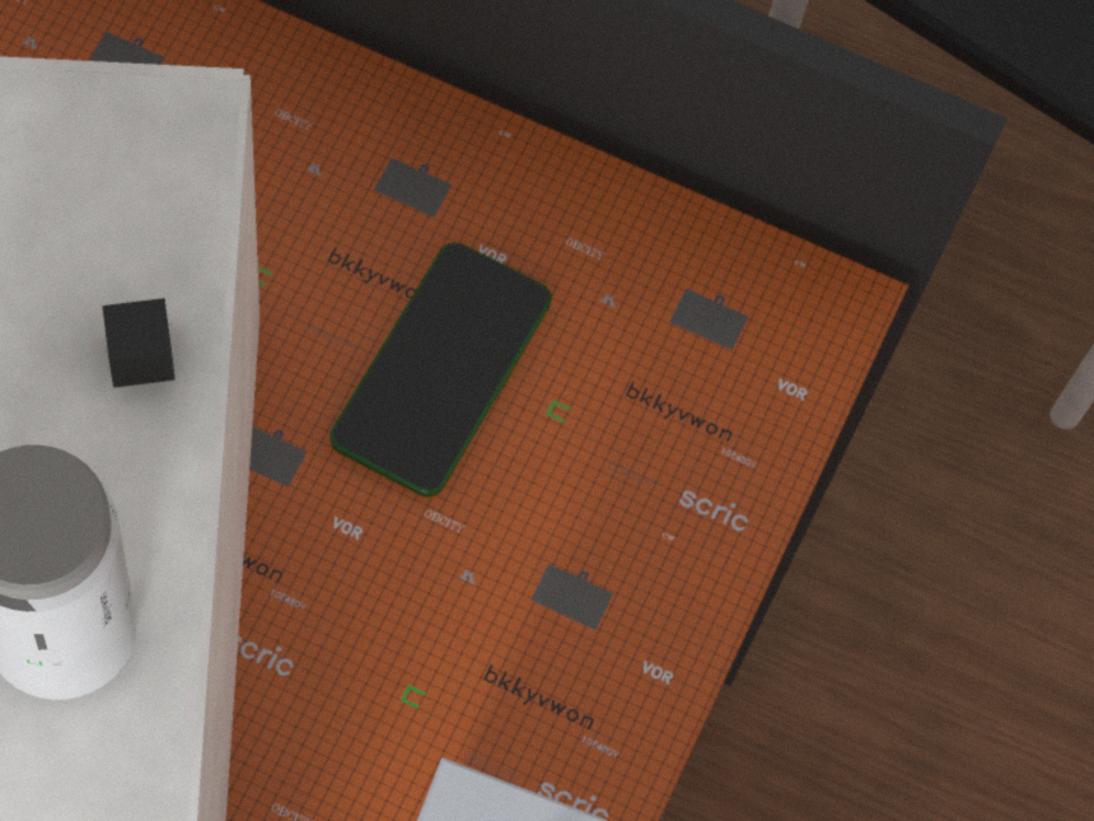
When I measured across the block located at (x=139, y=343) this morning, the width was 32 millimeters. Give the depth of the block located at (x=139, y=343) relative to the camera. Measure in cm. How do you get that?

Real size ~ 3.2 cm (as stated)
Endpoints: (107, 346), (170, 339)
Size in the image = sqrt((170 - 107)**2 + (346 - 339)**2) = 63 px
Focal length ~ 2670 px
Distance from the camera = focal length * real size / size in the image = 2670 * 3.2 / 63 = 135.6 cm
